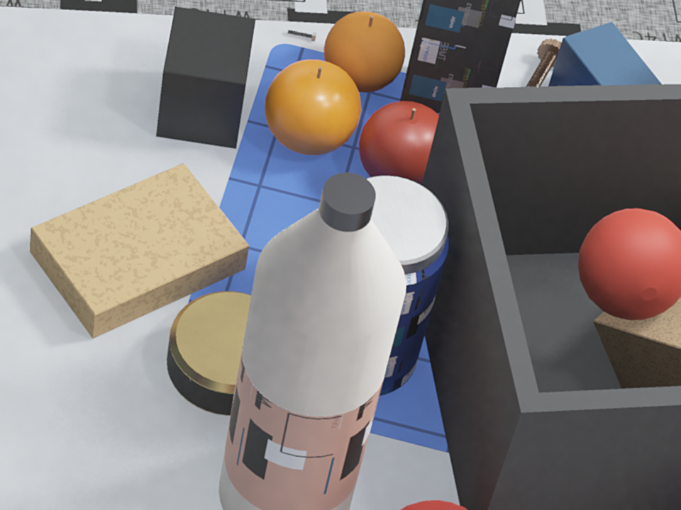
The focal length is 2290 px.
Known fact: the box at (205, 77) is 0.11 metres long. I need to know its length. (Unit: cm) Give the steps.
Physical span ≈ 11.0 cm (given)
Answer: 11.0 cm
